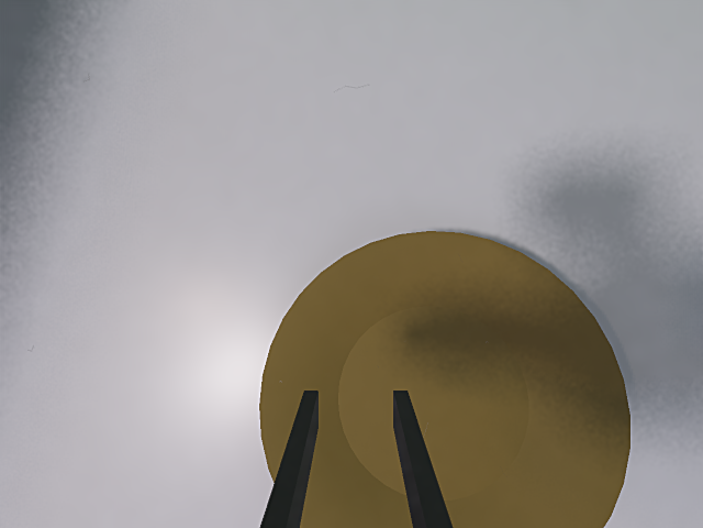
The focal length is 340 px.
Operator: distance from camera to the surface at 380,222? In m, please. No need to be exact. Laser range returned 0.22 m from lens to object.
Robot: That's 0.22 m.
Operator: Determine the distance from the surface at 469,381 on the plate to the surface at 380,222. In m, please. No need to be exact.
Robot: 0.11 m
